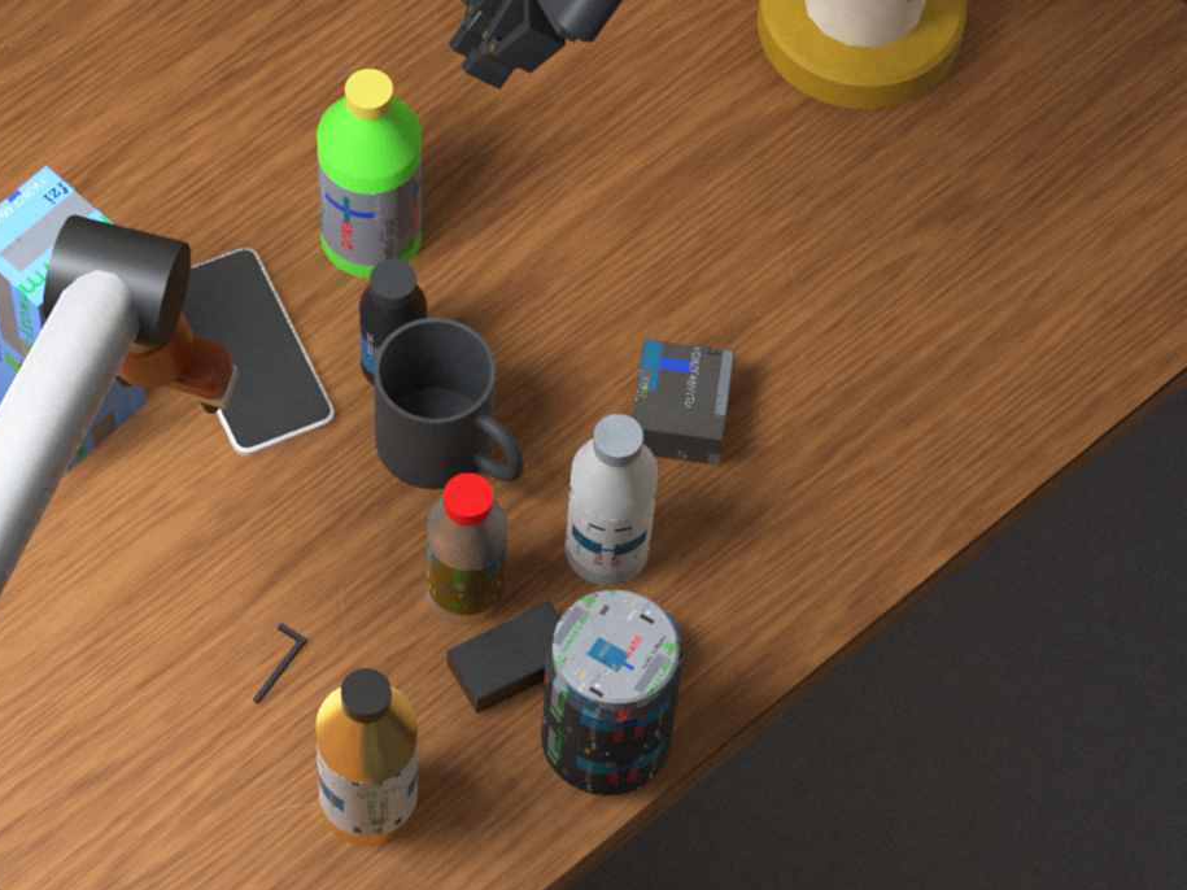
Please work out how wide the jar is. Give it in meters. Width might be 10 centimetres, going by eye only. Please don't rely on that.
About 0.08m
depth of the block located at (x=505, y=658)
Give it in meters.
About 2.41m
